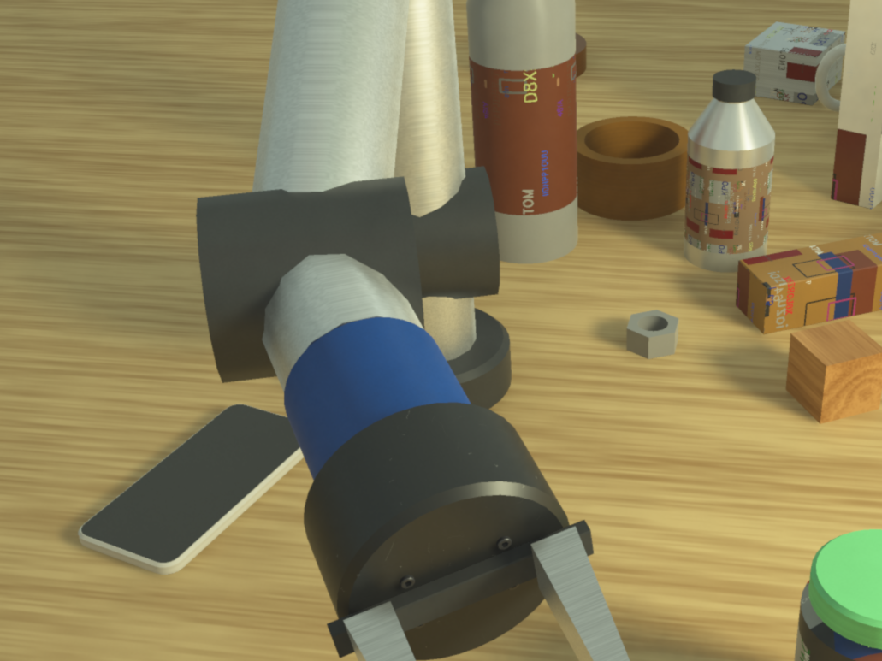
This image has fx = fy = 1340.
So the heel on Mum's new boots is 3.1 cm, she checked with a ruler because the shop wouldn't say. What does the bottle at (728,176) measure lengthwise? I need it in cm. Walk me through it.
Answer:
Depth ~ 95.6 cm
Endpoints: (724, 272), (734, 69)
Size in the image = sqrt((734 - 724)**2 + (272 - 69)**2) = 203 px
Actual size = depth * size in the image / focal length = 95.6 * 203 / 1340 = 14.5 cm
